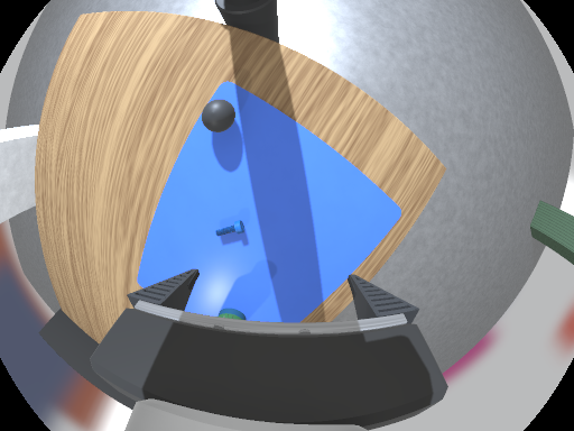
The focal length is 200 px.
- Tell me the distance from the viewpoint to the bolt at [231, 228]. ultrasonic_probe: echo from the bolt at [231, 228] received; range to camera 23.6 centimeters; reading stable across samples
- The depth is 23.6 centimeters.
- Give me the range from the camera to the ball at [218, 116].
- The depth is 16.9 centimeters.
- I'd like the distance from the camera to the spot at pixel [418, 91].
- Depth: 65.5 centimeters.
